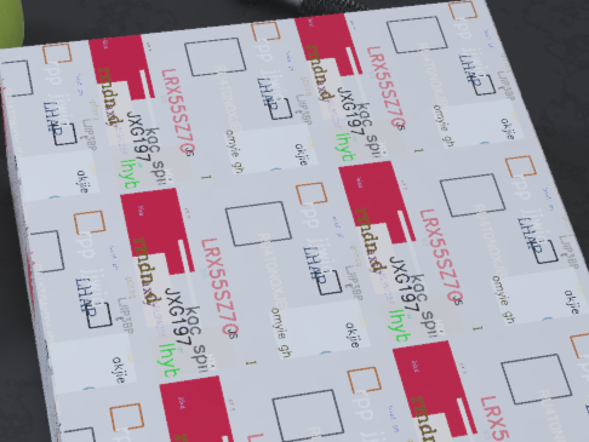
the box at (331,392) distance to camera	47.6 cm.
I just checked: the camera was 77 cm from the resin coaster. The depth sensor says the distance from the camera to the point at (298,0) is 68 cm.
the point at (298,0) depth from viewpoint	68 cm.
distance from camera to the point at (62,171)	55.2 cm.
